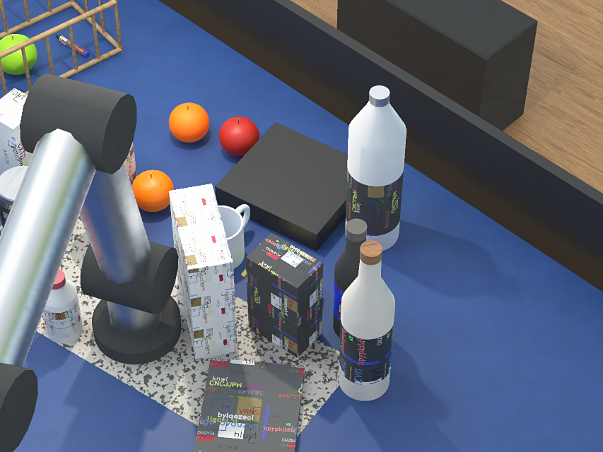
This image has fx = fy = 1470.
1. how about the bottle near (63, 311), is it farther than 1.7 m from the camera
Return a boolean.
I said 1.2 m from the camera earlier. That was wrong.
true
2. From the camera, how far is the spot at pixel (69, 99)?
roughly 1.79 m
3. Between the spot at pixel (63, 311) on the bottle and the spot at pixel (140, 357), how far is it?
roughly 0.13 m
